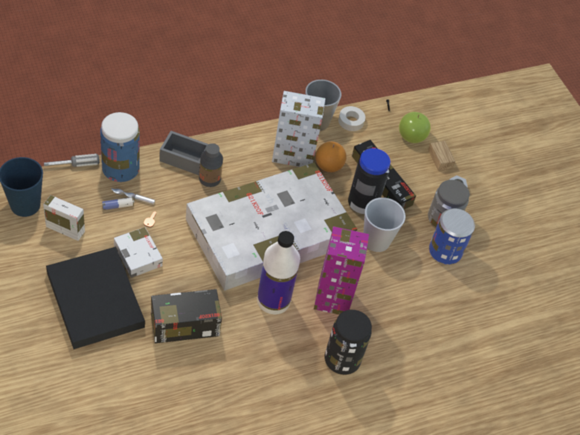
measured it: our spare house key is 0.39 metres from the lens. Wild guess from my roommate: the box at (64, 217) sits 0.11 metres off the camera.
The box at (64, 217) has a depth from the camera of 2.03 metres.
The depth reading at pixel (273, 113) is 3.34 metres.
